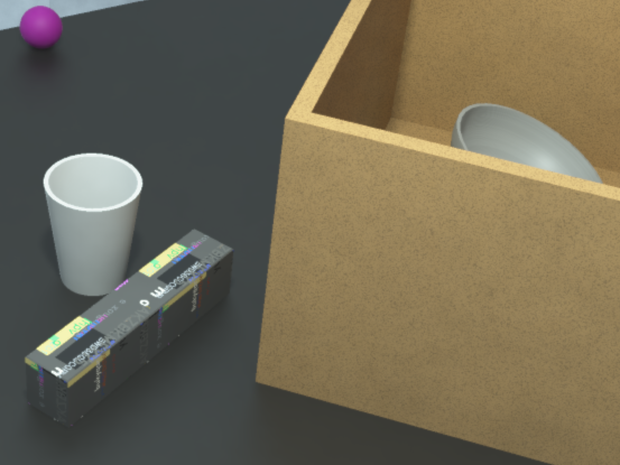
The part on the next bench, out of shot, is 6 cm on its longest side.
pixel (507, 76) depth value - 114.9 cm
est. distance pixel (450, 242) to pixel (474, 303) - 4.7 cm
